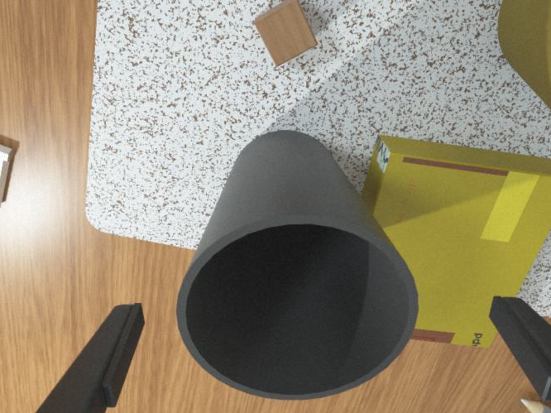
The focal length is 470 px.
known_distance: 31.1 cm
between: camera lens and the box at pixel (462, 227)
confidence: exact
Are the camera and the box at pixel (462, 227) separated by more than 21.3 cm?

Yes

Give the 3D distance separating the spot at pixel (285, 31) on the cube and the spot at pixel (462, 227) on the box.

I get 16.8 cm.

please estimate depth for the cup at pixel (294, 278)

29.5 cm.

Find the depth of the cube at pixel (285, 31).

That's 25.7 cm.

